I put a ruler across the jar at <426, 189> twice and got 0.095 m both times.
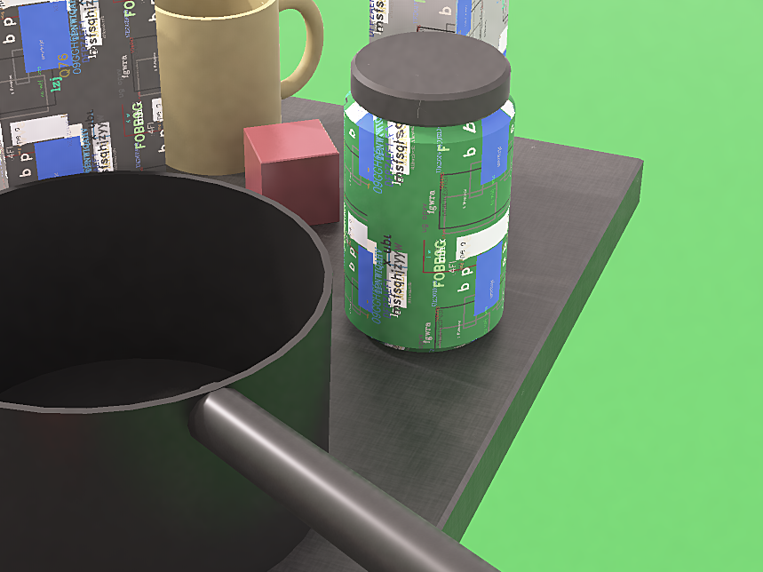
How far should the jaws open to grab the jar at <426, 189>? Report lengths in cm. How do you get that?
Physical size = 9.5 cm (from the question)
No estimate is needed, so the answer is 9.5 cm.
